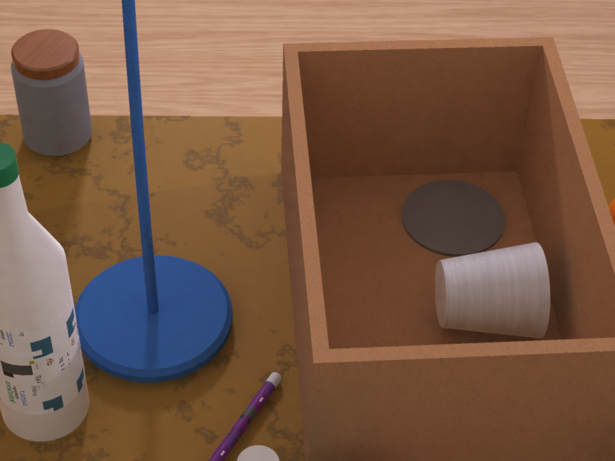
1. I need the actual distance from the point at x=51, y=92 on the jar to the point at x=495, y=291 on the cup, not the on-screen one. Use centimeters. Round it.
~48 cm
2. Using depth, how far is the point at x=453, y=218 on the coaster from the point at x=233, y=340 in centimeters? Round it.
~27 cm
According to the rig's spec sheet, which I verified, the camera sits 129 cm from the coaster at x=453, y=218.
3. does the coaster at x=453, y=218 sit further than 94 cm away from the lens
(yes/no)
yes
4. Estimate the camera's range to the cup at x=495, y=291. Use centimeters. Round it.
~113 cm
